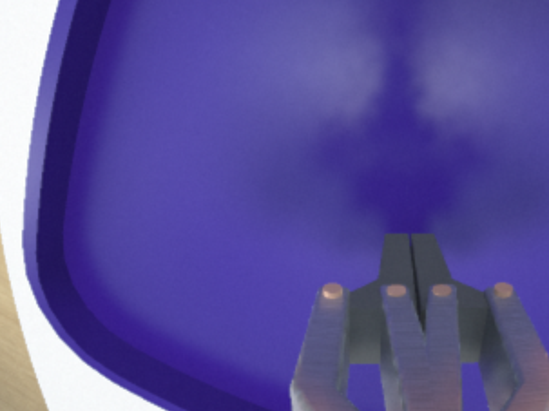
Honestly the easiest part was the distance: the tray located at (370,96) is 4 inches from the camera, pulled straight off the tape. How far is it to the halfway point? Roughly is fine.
2 inches.
